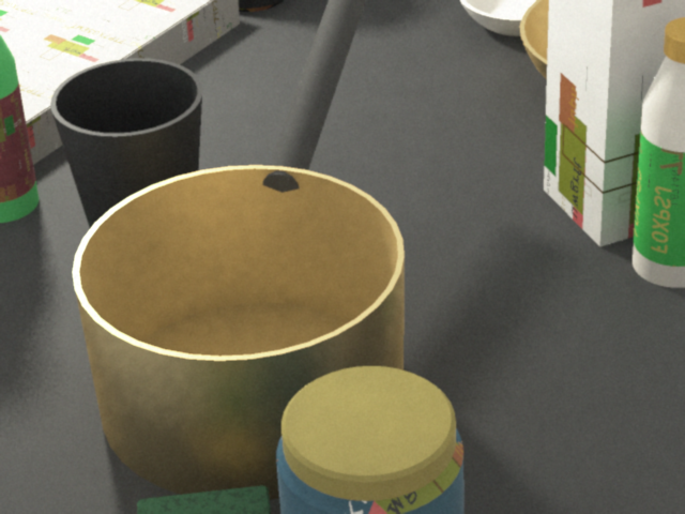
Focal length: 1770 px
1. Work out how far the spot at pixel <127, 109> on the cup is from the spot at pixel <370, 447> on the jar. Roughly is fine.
Around 0.38 meters, point to point.
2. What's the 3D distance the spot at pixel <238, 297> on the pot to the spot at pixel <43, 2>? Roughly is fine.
The distance is about 0.37 meters.
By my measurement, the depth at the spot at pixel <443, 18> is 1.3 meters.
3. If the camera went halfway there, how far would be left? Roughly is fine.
Going by the figure you gave, it's 0.65 meters.
